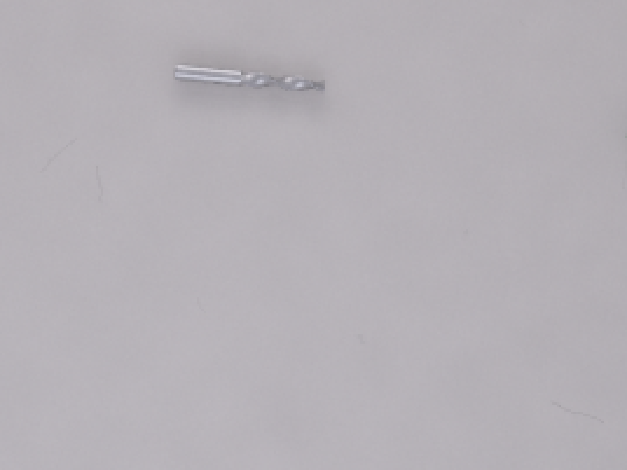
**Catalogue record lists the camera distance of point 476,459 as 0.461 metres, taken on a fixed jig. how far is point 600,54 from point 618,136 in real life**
Approximately 0.045 metres

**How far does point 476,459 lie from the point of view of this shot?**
0.461 metres

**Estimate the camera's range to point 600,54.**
Approximately 0.481 metres

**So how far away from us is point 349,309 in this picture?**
Approximately 0.459 metres

